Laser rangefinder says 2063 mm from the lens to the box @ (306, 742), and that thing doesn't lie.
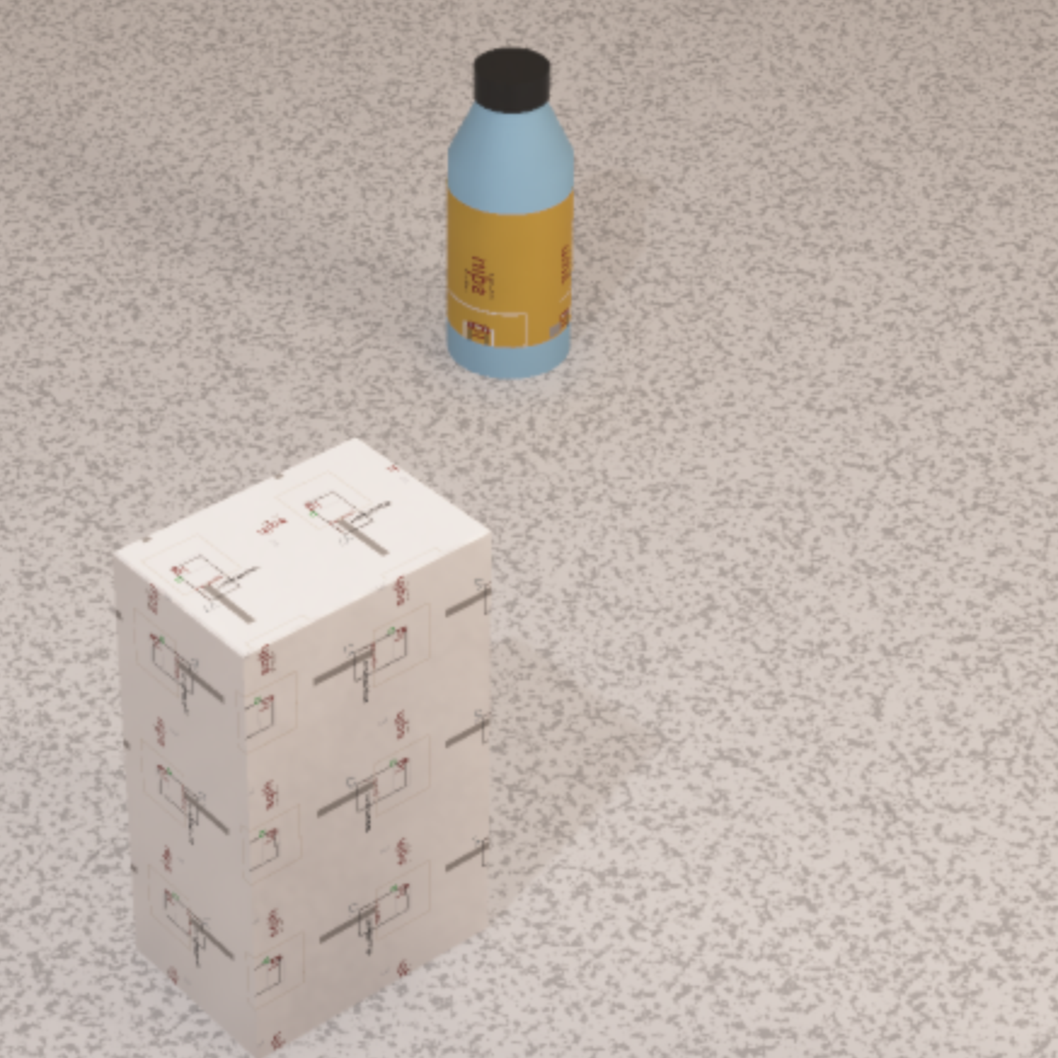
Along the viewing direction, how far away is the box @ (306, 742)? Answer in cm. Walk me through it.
Depth ≈ 206.3 cm (your figure)
No estimate is needed, so the answer is 206.3 cm.
